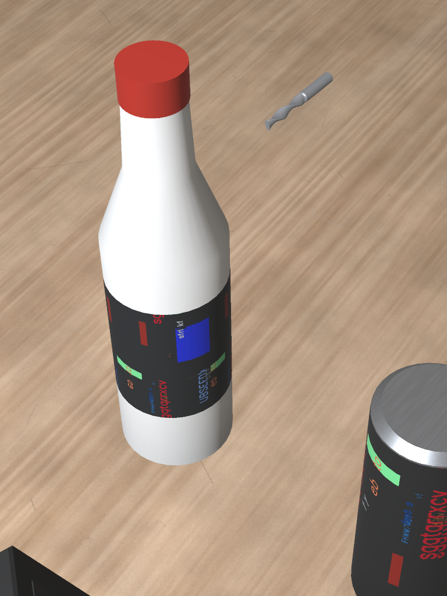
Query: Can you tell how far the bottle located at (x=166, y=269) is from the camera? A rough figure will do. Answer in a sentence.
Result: I'd say 20 in.
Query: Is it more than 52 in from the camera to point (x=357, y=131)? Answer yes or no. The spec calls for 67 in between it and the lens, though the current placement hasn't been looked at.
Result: no
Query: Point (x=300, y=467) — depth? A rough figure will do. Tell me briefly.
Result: About 24 in from the camera.
